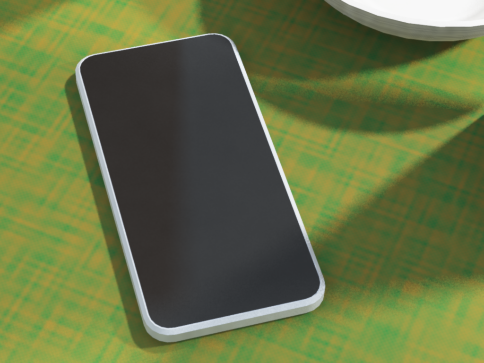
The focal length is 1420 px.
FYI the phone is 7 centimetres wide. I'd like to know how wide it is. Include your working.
True size ≈ 7.0 cm (given)
So the width is 7.0 cm.
